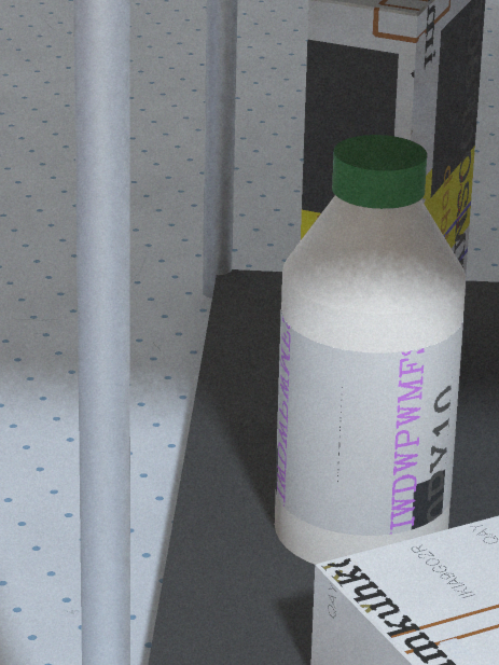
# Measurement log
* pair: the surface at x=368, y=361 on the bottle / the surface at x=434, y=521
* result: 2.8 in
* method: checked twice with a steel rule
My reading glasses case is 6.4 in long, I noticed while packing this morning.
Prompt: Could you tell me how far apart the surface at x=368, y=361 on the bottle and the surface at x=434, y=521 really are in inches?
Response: 2.8

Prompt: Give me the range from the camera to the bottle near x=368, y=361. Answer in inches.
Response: 29.1

